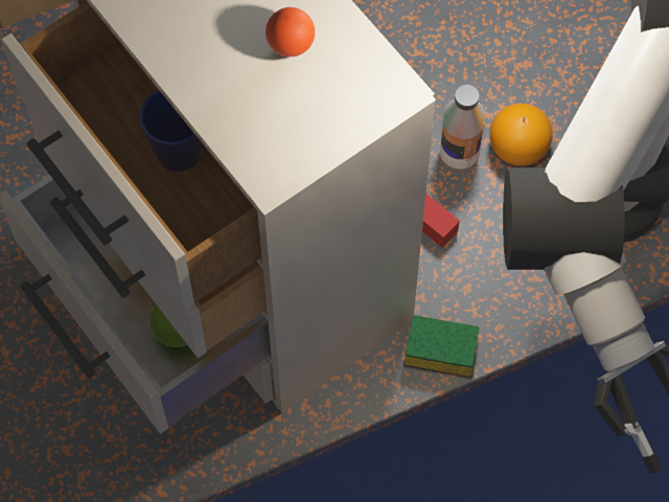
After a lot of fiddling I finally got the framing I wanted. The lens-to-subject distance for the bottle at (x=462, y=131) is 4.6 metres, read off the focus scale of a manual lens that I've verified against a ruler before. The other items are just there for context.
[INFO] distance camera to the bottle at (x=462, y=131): 4.6 metres
